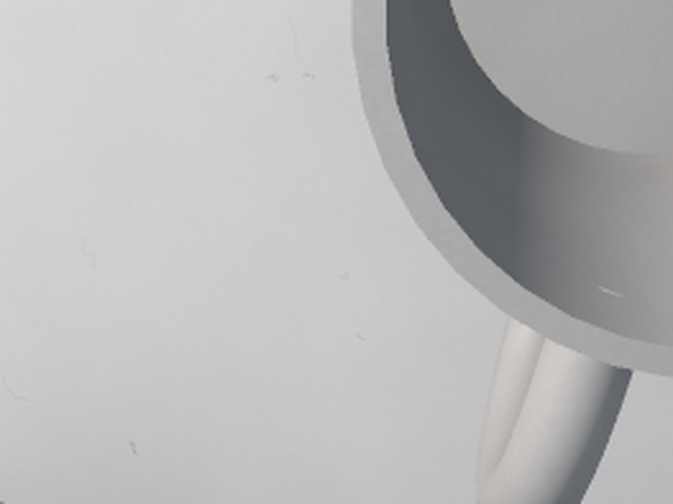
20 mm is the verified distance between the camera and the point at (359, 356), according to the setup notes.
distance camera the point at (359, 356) About 20 centimeters, going by the photo. Is 20 mm a typo?
